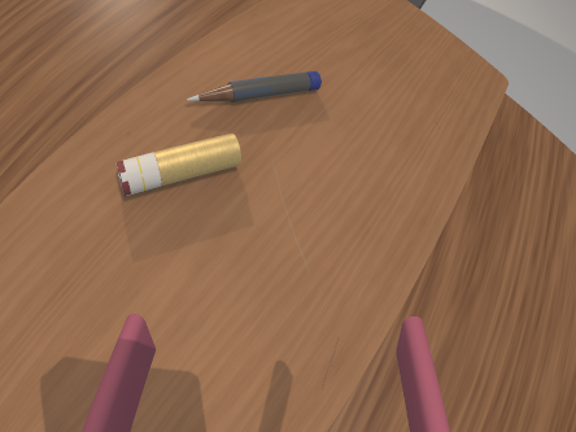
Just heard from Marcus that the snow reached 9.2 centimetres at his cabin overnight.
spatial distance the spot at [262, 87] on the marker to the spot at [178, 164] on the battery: 7.7 centimetres
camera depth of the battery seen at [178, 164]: 20.2 centimetres
